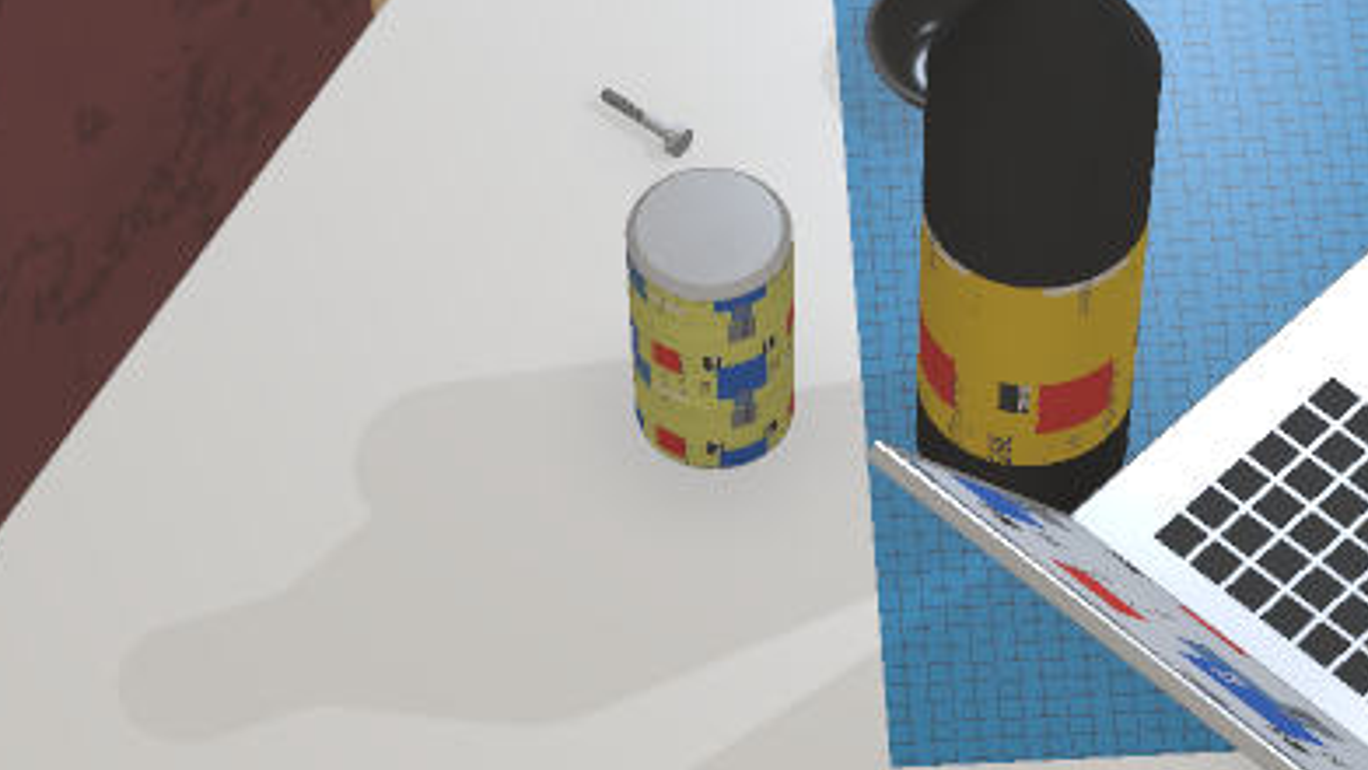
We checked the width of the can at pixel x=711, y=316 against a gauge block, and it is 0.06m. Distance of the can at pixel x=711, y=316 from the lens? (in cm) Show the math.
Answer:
Real span = 6.0 cm (from the question)
Edge pixels: (631, 318), (792, 318)
Apparent span = 792 - 631 = 161 px
Focal length ≈ 4610 px
Distance = focal length · real span / apparent span = 4610 · 6.0 / 161 = 171.8 cm
